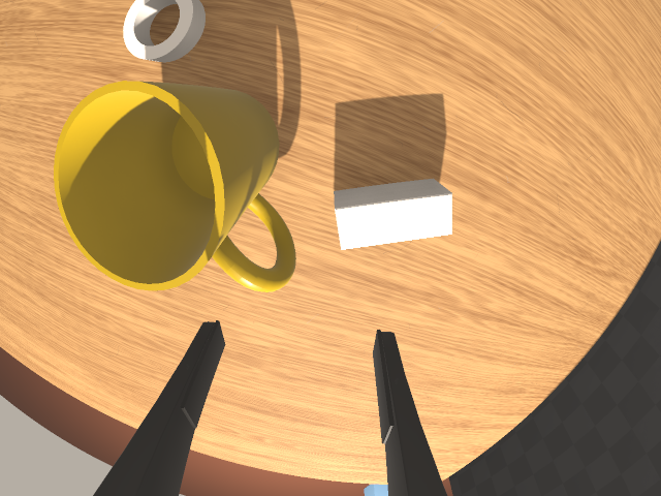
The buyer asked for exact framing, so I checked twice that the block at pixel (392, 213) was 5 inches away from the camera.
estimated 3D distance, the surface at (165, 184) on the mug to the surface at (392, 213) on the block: 4 inches
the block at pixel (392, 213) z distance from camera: 5 inches
